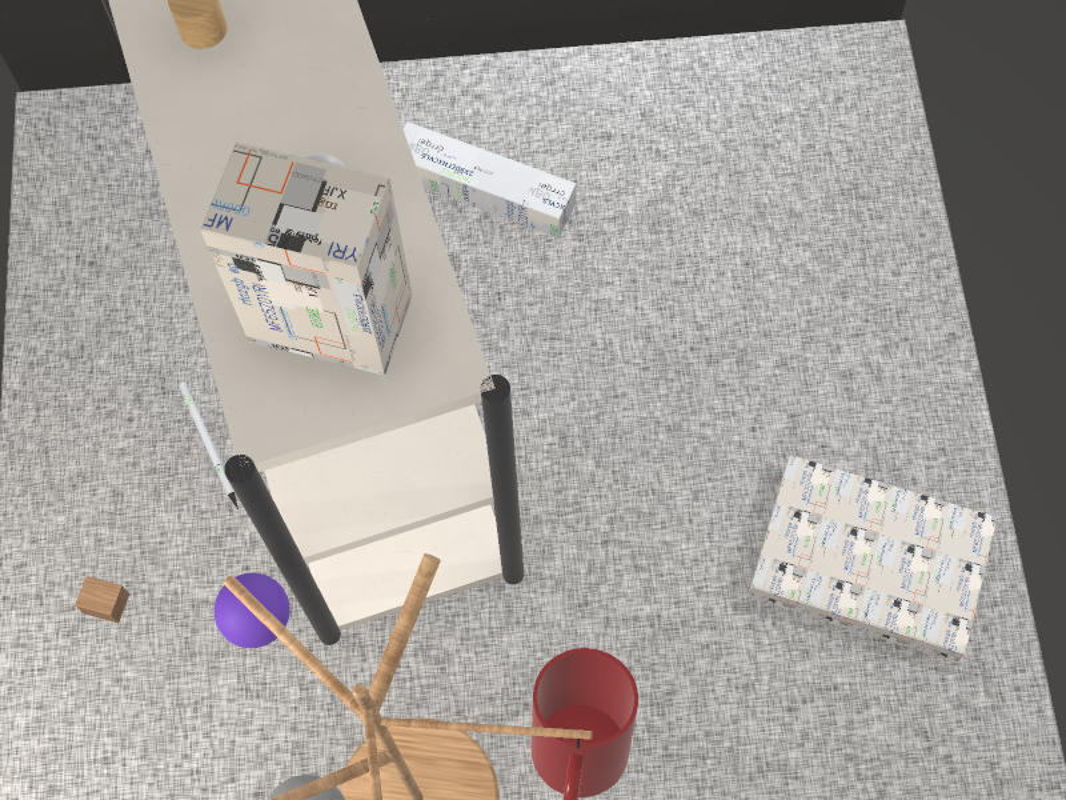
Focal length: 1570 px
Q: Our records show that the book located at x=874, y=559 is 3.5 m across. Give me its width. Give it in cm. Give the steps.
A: 3.5 m can't be right, so I'll go by the picture.
Distance from the camera ≈ 142.7 cm
Edges: (768, 526), (979, 590)
Apparent size = sqrt((979 - 768)^2 + (590 - 526)^2) = 220 px
Real size = distance from the camera * apparent size / focal length = 142.7 * 220 / 1570 = 20.0 cm
